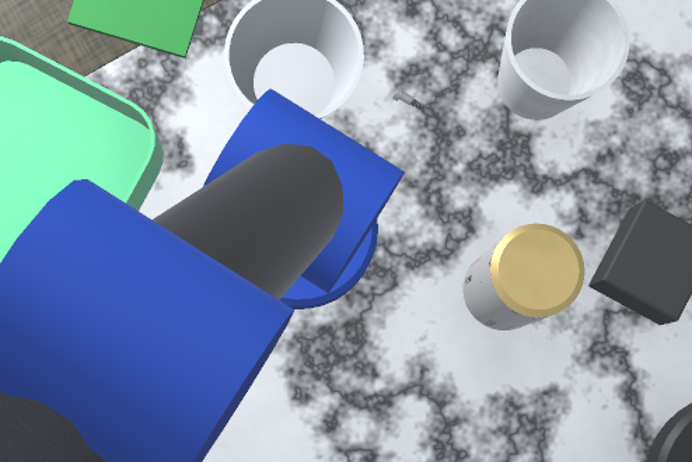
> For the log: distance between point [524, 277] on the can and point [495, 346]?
Somewhere around 138 mm.
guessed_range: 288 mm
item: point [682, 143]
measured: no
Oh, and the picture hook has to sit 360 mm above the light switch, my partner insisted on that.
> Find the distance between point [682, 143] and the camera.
920 mm, roughly.
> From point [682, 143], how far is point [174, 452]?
approx 587 mm
